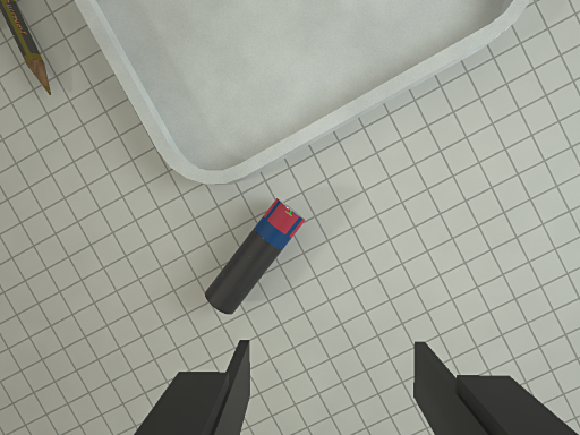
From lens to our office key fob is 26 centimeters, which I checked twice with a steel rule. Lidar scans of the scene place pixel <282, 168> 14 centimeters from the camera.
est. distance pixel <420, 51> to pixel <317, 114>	5 centimeters
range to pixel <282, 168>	14 centimeters
